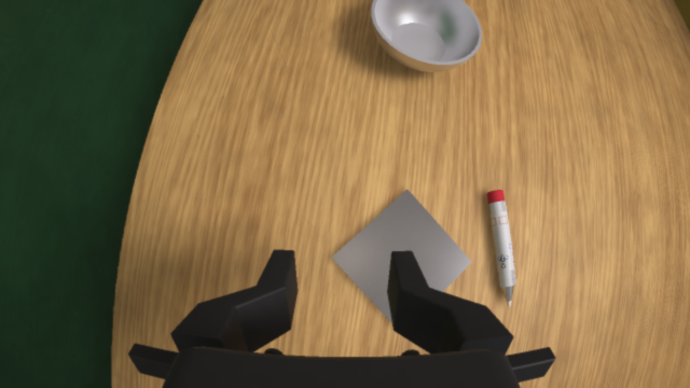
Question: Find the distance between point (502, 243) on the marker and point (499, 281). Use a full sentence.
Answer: Point (502, 243) on the marker and point (499, 281) are 3.3 centimetres apart.

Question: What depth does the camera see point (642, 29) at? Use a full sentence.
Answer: The scene depth at point (642, 29) is 33.6 centimetres.

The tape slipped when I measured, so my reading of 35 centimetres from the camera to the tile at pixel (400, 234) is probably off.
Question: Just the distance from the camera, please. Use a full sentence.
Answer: The camera sees the tile at pixel (400, 234) at a depth of 24.3 centimetres.

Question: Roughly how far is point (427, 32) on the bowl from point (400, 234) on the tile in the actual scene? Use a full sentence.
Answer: Between point (427, 32) on the bowl and point (400, 234) on the tile, the distance is 19.9 centimetres.

